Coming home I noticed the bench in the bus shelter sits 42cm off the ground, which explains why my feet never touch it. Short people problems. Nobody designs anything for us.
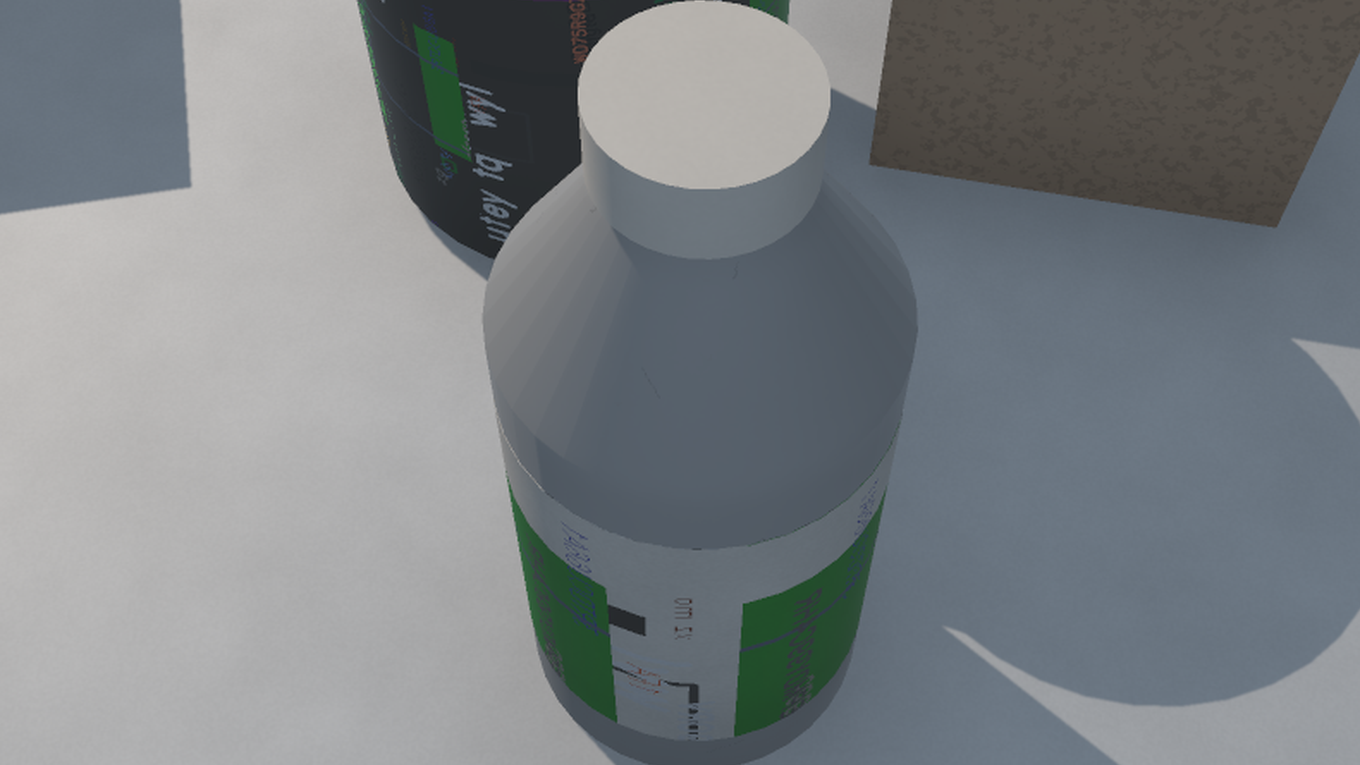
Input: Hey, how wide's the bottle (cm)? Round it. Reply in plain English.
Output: Just about 6cm.
